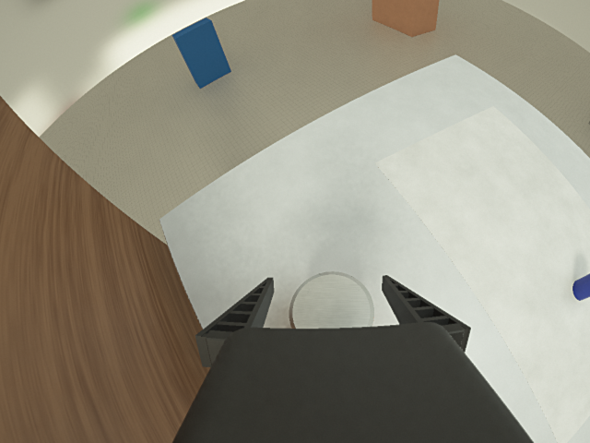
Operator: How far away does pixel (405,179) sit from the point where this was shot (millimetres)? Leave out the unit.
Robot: 391
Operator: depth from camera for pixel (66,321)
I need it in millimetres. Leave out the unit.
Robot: 166
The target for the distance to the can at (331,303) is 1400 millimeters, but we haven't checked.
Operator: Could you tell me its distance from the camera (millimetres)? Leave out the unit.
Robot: 226
